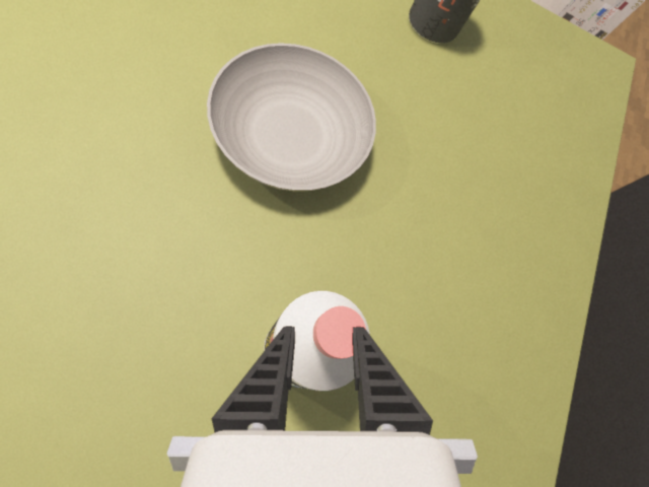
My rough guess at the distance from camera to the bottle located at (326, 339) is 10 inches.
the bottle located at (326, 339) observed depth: 9 inches
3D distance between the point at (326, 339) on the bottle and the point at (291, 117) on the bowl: 12 inches
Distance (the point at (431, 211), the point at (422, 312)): 5 inches
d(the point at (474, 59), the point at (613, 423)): 23 inches
